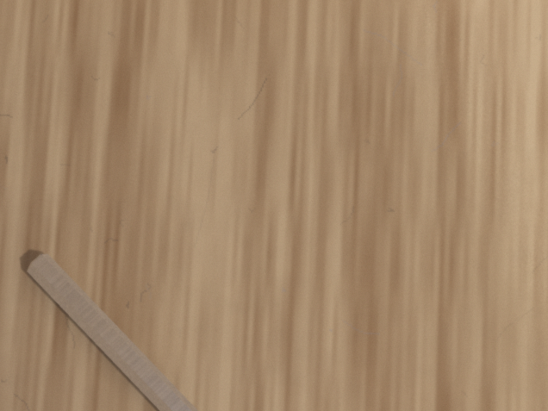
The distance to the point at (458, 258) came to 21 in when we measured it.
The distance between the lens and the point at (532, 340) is 21 in.
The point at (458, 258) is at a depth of 21 in.
